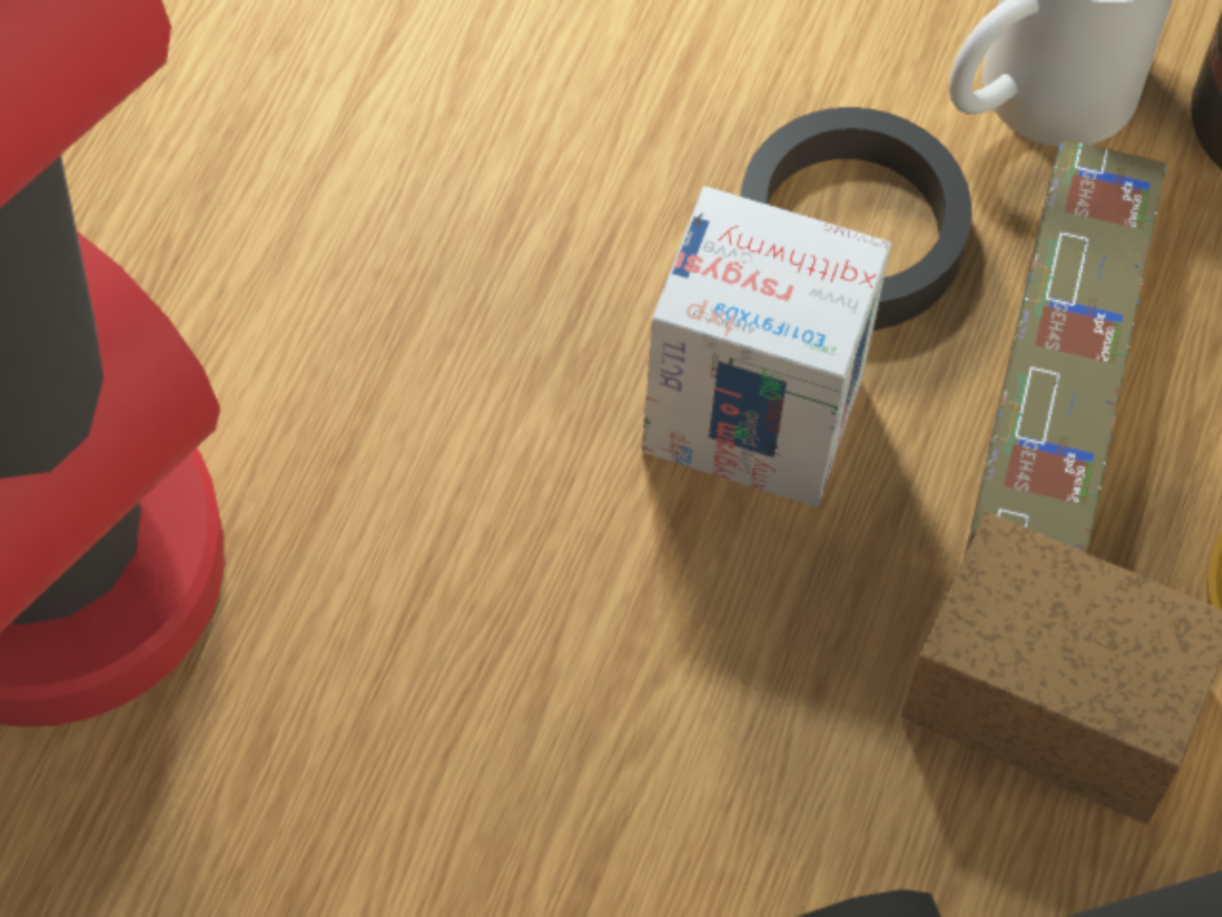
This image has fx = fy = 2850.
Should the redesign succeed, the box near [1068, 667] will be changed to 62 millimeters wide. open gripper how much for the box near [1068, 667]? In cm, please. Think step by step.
Depth: about 106.8 cm
Edge pixels: (939, 614), (1196, 722)
Apparent span = sqrt((1196 - 939)^2 + (722 - 614)^2) = 279 px
Physical span = depth * apparent span / focal length = 106.8 * 279 / 2850 = 10.5 cm
